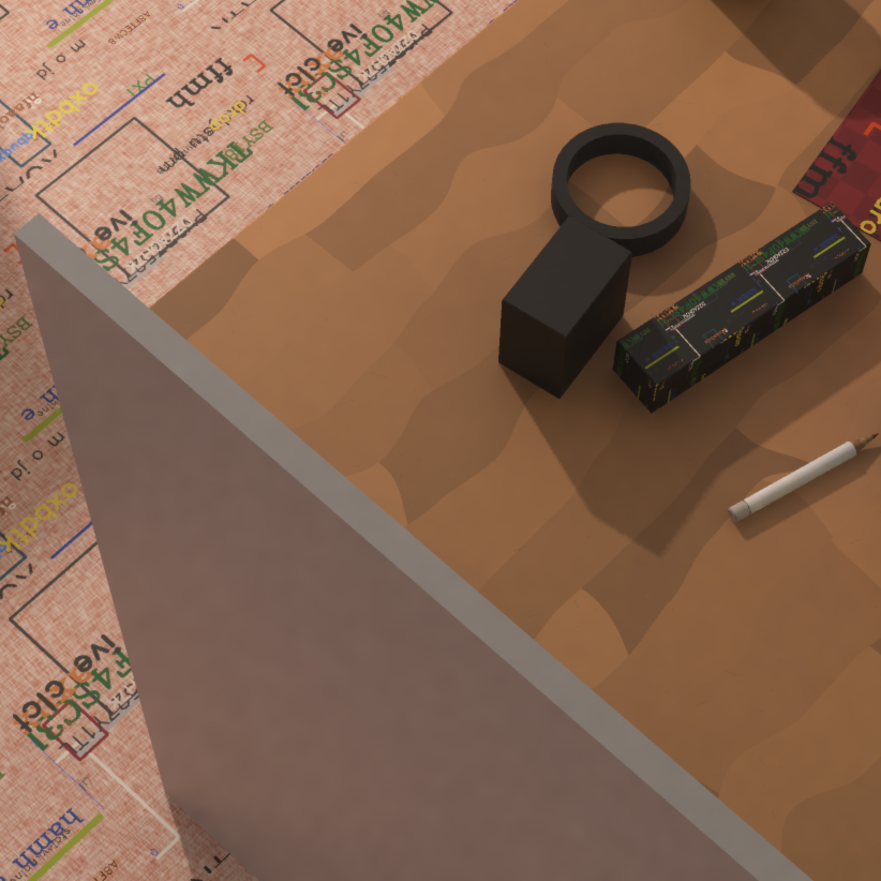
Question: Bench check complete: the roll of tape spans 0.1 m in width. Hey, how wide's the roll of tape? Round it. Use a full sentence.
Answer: Edge to edge, the roll of tape spans 0.1 m.

